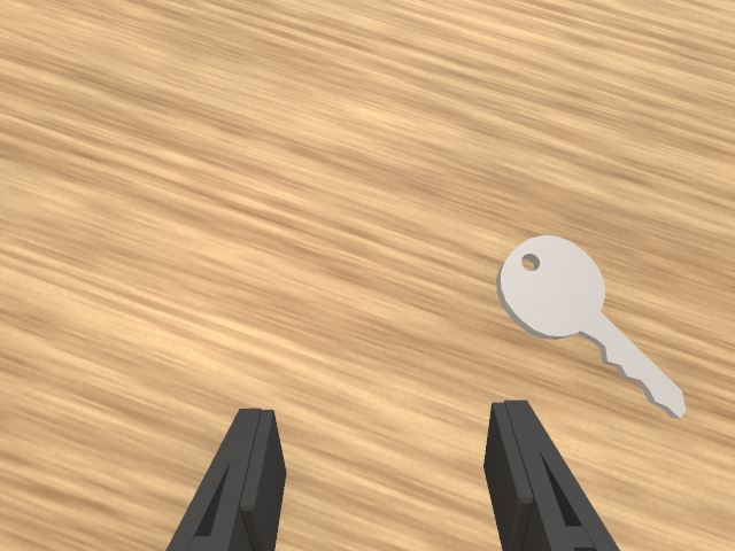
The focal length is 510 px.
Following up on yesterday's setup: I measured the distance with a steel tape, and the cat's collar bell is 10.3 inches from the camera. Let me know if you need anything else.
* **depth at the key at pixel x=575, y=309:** 4.2 inches
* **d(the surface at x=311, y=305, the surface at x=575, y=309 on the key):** 2.2 inches
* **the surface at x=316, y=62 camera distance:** 5 inches
